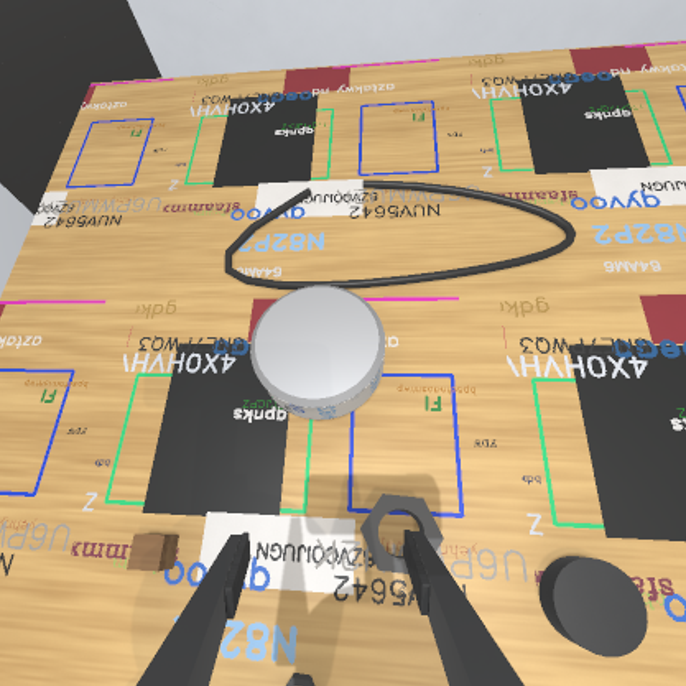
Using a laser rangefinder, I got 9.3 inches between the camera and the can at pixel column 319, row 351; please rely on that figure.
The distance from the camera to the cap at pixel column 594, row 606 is 7.2 inches.
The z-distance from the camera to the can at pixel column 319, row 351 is 9.3 inches.
